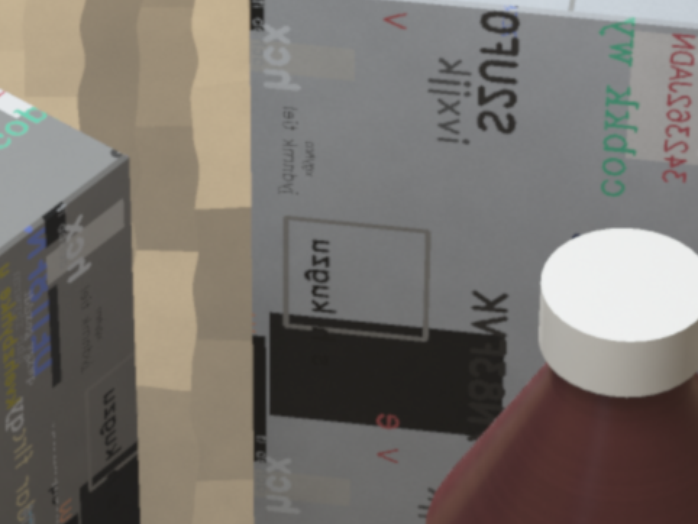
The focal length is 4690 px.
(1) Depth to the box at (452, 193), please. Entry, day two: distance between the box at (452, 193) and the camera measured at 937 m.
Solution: Roughly 937 millimetres. The 937 m figure must have the wrong number or unit.
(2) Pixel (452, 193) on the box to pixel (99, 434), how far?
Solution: 86 millimetres
